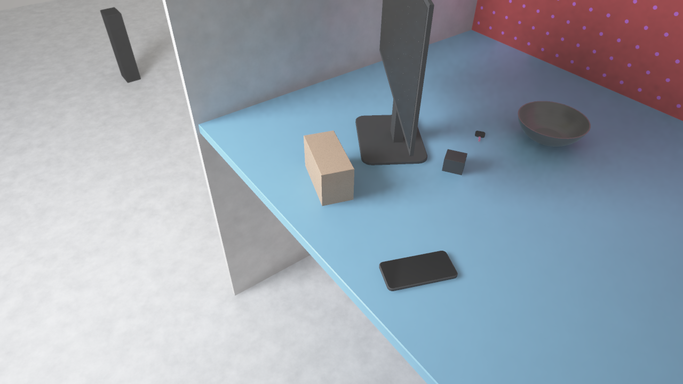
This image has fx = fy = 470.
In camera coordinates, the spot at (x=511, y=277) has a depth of 36.3 inches.
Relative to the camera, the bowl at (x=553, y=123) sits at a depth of 51.6 inches.
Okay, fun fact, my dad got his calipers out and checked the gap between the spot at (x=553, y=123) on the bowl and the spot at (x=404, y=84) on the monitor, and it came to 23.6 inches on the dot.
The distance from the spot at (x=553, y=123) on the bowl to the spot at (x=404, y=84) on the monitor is 23.6 inches.
